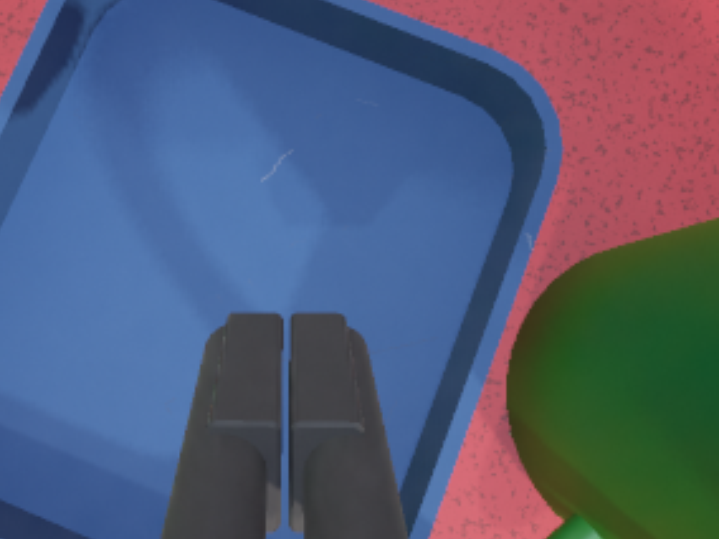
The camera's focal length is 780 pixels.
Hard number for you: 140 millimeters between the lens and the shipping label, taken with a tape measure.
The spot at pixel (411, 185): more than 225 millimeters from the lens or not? No.
